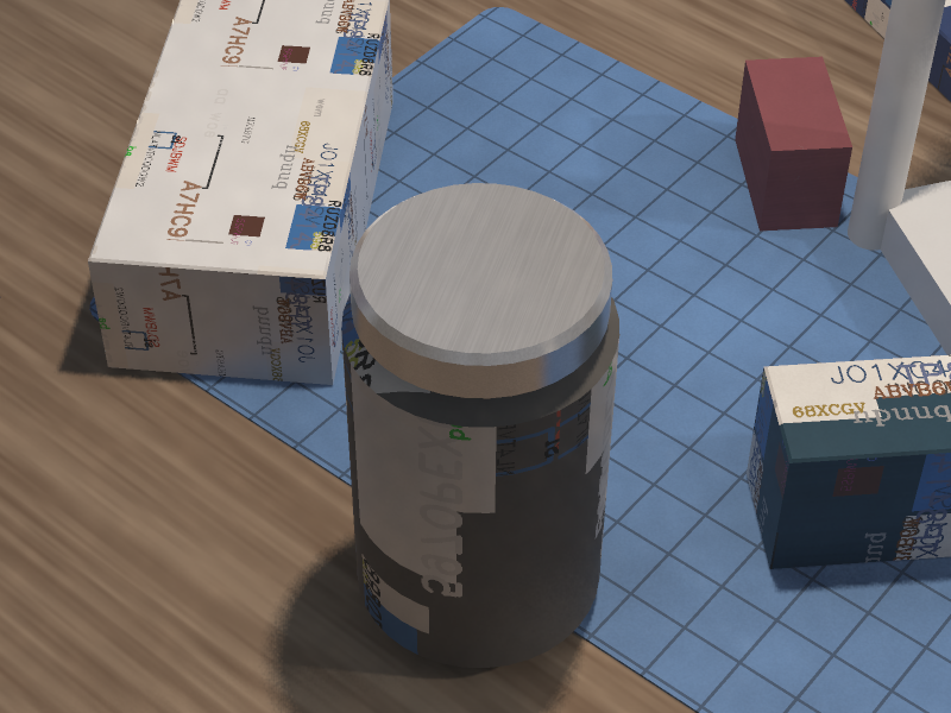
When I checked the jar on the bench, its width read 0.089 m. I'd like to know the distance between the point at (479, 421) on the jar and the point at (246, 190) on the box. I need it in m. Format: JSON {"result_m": 0.233}
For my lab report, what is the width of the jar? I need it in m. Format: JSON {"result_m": 0.089}
